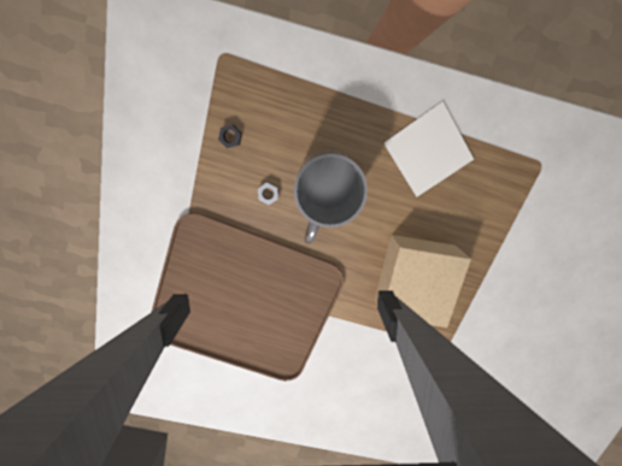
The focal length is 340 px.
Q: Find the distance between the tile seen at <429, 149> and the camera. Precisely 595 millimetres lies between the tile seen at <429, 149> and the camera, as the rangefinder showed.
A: 595 millimetres from the camera.
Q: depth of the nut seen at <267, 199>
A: That's 616 millimetres.
